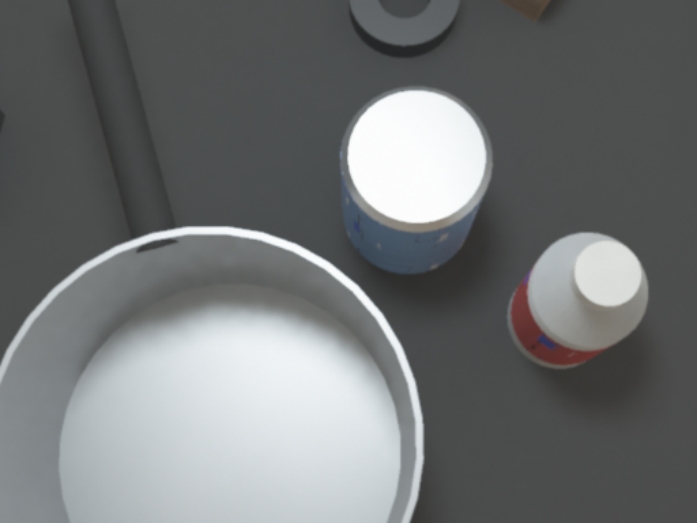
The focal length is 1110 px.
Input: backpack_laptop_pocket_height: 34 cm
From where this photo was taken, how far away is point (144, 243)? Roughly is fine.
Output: Roughly 52 cm
